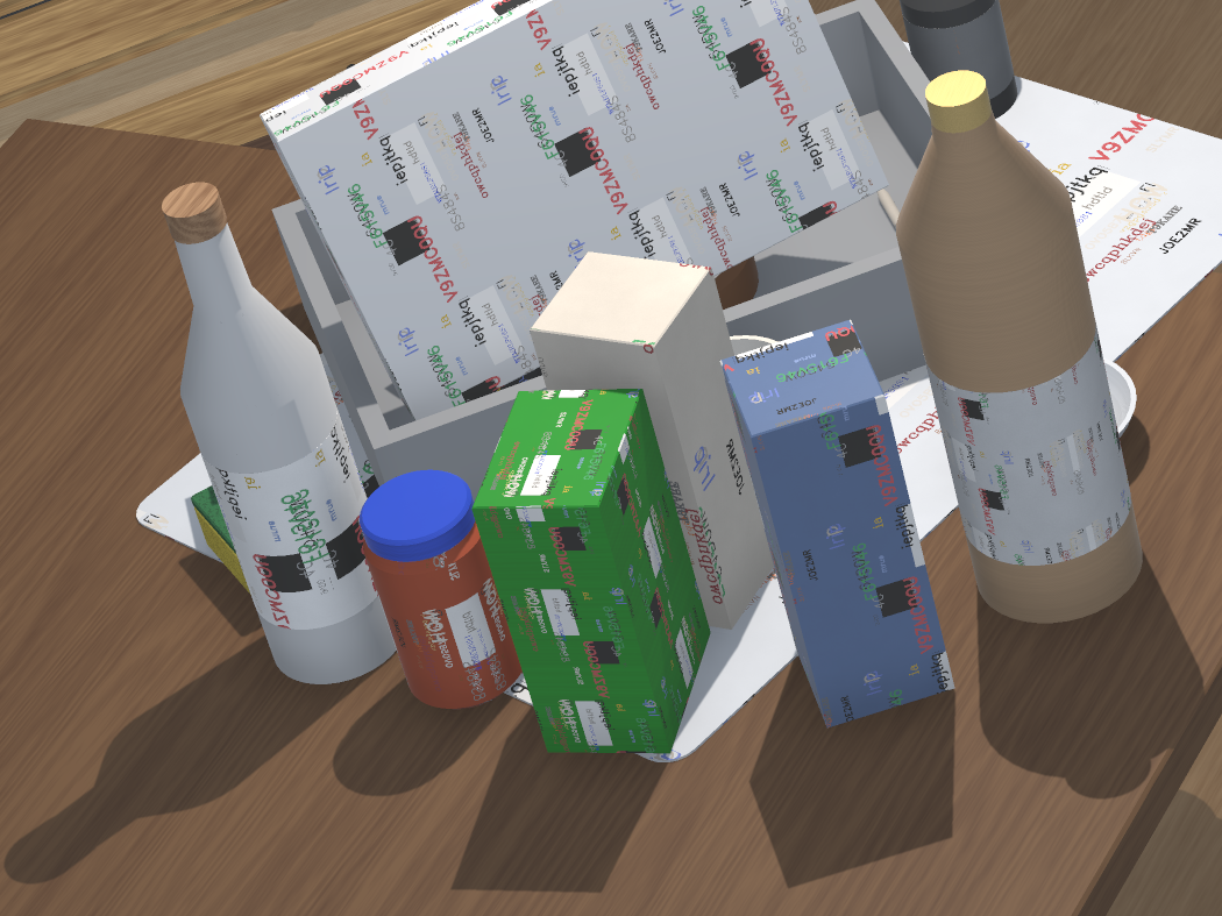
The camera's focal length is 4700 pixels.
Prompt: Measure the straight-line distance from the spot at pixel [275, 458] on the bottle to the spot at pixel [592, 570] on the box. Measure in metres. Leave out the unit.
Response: 0.19

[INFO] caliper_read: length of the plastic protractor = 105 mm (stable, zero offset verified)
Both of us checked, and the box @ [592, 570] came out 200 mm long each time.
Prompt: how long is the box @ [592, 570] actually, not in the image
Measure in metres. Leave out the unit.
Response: 0.2

